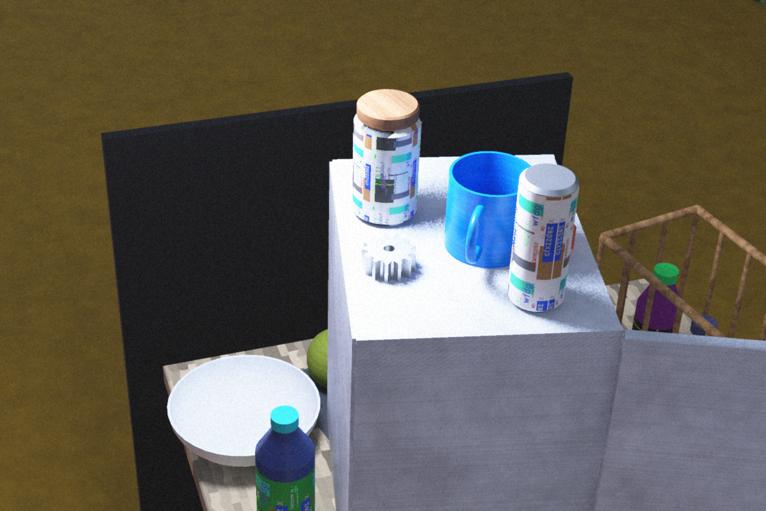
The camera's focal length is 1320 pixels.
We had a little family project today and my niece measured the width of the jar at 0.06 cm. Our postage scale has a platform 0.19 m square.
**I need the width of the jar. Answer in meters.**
0.06 cm can't be right. It looks like about 0.06 m.

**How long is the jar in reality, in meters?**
0.14 m.

